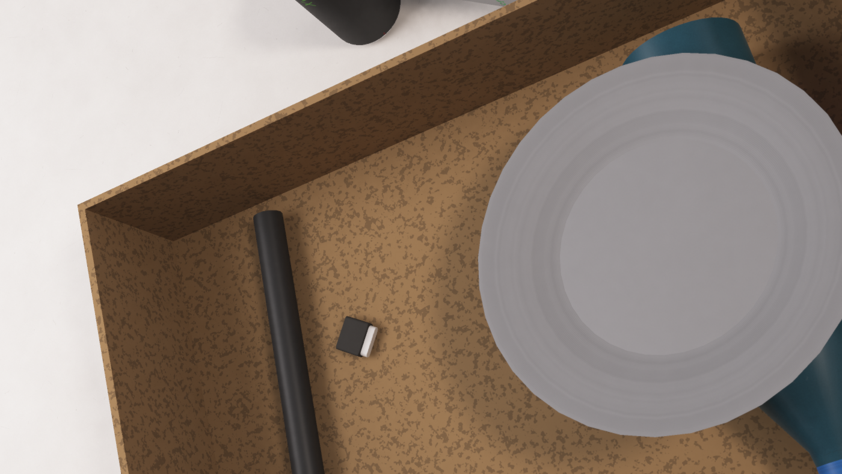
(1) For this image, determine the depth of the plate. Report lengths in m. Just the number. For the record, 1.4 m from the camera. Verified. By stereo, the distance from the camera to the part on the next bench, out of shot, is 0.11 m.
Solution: 1.4
